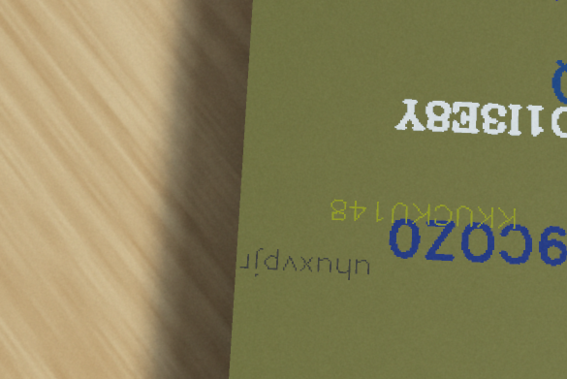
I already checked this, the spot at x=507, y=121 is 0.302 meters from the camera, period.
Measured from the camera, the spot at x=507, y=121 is 0.302 meters away.
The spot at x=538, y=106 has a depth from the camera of 0.303 meters.
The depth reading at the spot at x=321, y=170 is 0.299 meters.
